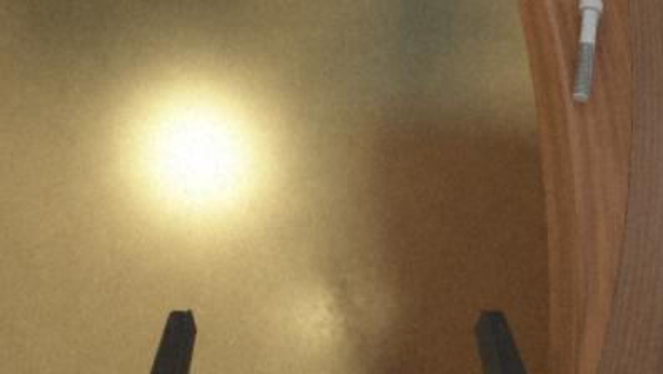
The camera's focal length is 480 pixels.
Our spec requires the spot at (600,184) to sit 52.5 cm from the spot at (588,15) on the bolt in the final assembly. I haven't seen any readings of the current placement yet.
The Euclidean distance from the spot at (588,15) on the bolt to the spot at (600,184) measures 6.2 cm.
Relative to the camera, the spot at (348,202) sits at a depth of 100.5 cm.
